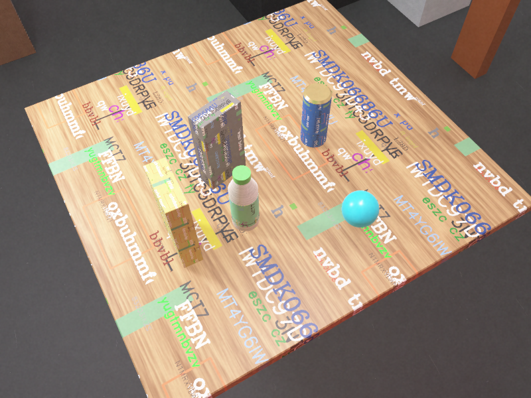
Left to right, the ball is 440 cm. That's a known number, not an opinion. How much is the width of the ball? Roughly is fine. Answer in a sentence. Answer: That 440 cm doesn't fit this picture. I'd estimate 6 cm.
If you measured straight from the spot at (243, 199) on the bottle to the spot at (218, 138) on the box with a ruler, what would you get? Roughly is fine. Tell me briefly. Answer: Just about 12 cm.
